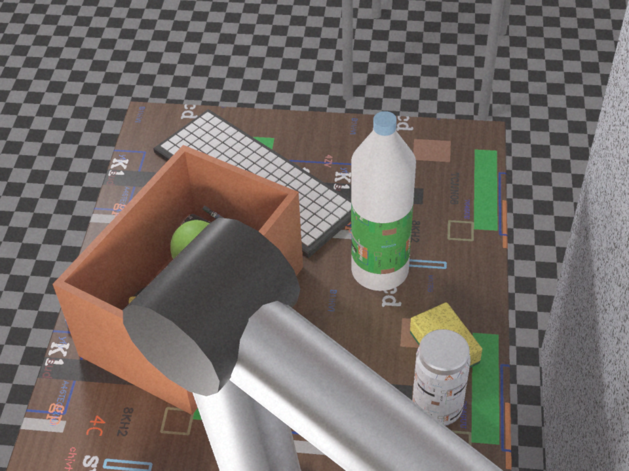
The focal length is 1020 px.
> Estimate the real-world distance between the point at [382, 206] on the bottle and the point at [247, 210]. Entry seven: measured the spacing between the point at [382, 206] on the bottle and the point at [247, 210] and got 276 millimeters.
276 millimeters
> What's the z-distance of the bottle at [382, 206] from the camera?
1649 millimeters
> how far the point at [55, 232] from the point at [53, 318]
319 millimeters
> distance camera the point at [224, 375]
899 millimeters
